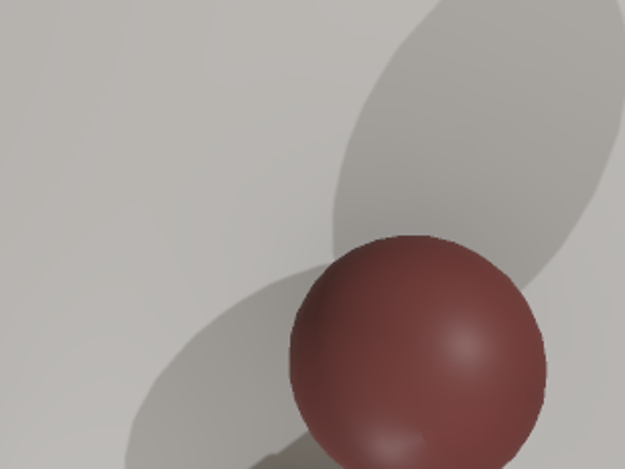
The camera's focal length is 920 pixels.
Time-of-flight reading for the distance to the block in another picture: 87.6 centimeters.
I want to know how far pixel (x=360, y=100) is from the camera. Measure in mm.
I'd say 167mm.
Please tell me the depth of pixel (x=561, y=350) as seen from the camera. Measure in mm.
Somewhere near 186mm.
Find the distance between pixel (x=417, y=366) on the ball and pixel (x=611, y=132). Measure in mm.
It's about 61mm.
